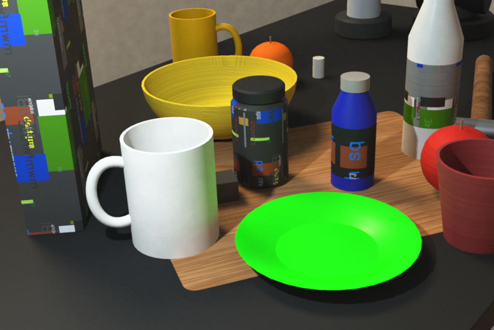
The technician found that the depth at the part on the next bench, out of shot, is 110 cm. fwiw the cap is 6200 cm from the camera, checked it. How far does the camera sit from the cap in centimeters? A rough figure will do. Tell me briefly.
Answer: 6200 cm can't be right. It looks like about 109 cm.
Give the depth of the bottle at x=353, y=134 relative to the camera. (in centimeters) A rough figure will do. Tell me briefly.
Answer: 73 cm or so.
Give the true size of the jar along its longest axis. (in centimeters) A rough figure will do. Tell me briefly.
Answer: About 12 cm.
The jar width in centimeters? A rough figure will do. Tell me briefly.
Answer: Probably around 6 cm.
